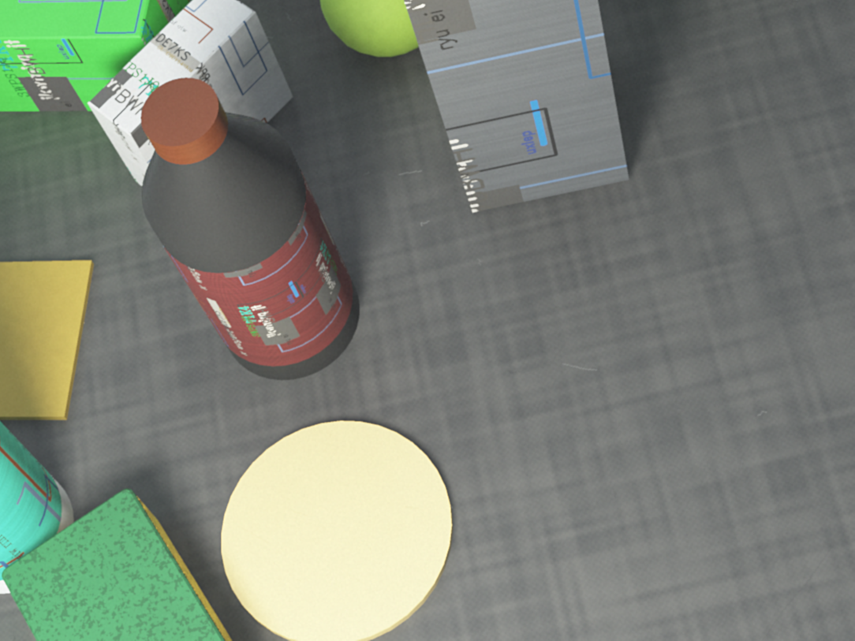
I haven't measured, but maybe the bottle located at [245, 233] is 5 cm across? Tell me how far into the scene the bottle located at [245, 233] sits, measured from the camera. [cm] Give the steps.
Physical size ~ 6.1 cm
Endpoints: (176, 267), (307, 186)
Size in pixels = sqrt((307 - 176)**2 + (267 - 186)**2) = 154 px
Focal length ~ 1900 px
Depth = focal length * physical size / size in pixels = 1900 * 6.1 / 154 = 75.3 cm
